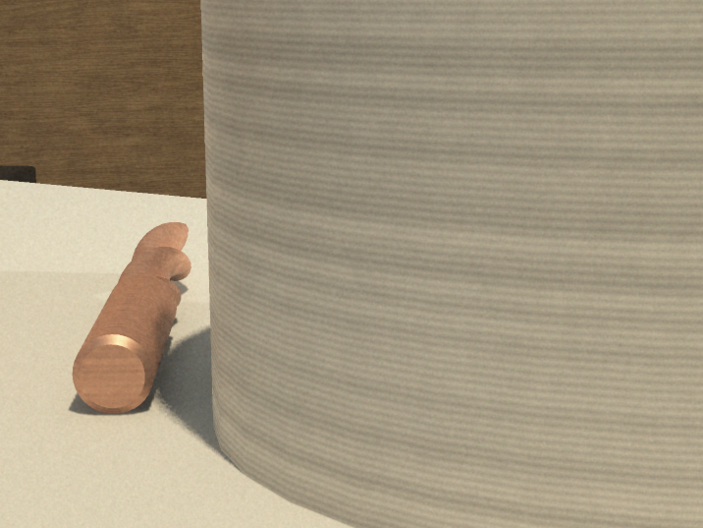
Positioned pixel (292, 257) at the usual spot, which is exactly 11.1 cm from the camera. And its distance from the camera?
In camera coordinates, pixel (292, 257) has a depth of 11.1 cm.

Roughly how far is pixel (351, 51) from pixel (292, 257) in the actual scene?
The 3D distance between pixel (351, 51) and pixel (292, 257) comes to 1.5 cm.

